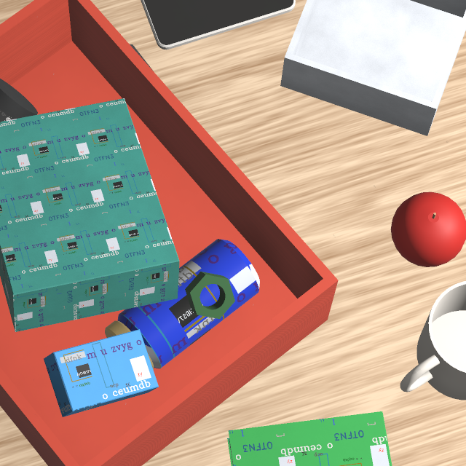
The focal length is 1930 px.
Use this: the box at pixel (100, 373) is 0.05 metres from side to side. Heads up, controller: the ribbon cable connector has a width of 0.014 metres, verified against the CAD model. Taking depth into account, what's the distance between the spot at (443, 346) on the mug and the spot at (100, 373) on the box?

I get 0.3 metres.

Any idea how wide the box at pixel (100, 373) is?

According to the information above, 0.05 metres.

